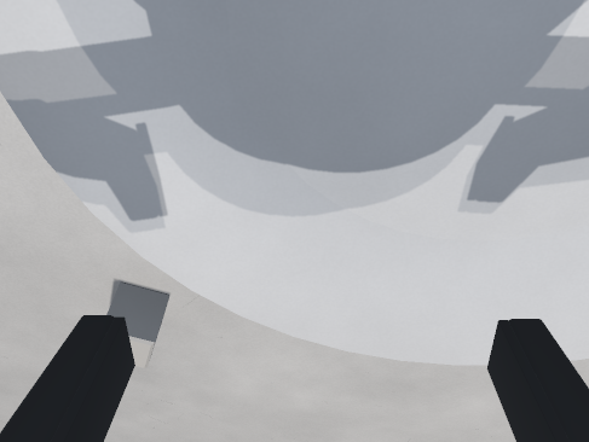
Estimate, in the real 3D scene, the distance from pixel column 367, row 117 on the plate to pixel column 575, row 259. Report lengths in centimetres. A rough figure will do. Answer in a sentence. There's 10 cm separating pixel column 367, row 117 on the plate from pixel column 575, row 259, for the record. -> The 3D distance between pixel column 367, row 117 on the plate and pixel column 575, row 259 comes to 10 cm.
